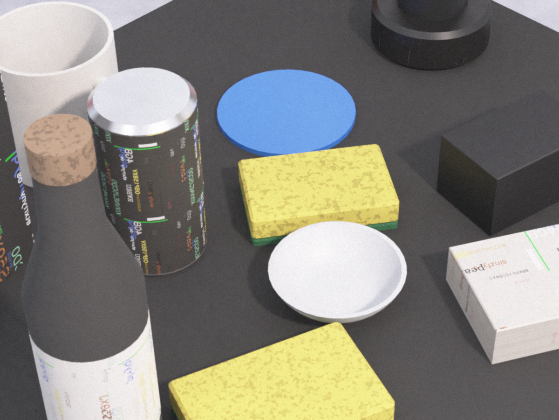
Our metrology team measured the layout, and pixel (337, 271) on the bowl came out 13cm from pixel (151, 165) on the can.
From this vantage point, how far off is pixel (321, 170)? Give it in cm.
~77.6cm.

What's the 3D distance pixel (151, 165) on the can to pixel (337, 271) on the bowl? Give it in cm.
13cm.

